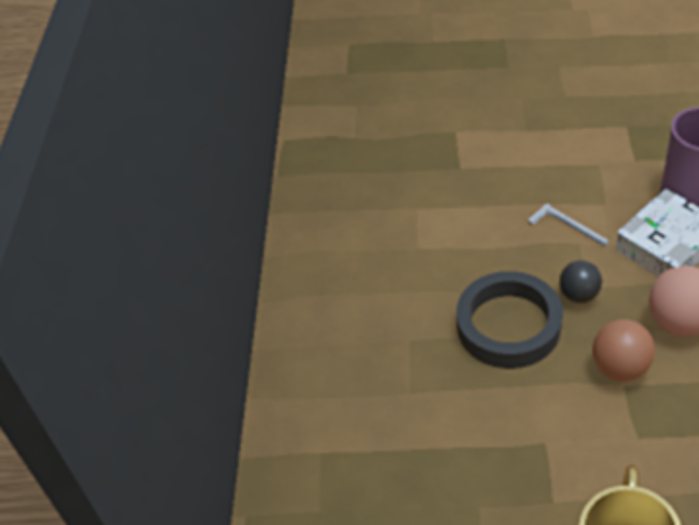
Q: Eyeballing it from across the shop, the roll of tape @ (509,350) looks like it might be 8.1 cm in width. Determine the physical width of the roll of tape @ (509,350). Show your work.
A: Depth ≈ 95.4 cm
Edges: (457, 319), (562, 319)
Apparent size = 562 − 457 = 105 px
Focal length ≈ 1010 px
Physical size = depth × apparent size ÷ focal length = 95.4 × 105 ÷ 1010 = 9.9 cm
